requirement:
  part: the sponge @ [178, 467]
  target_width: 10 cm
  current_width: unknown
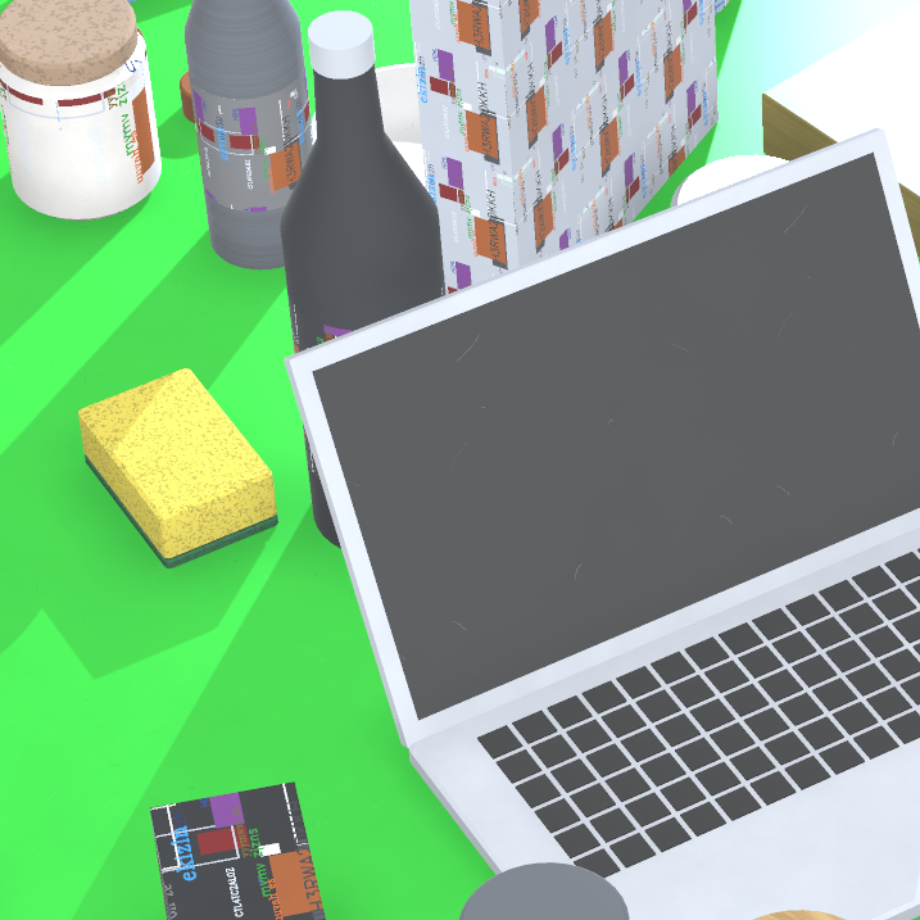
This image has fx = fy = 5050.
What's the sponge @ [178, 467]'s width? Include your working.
Depth ≈ 252.6 cm
Edges: (122, 509), (234, 424)
Span in the image = √((234 − 122)² + (509 − 424)²) = 141 px
True span = depth × span in the image ÷ focal length = 252.6 × 141 ÷ 5050 = 7.1 cm
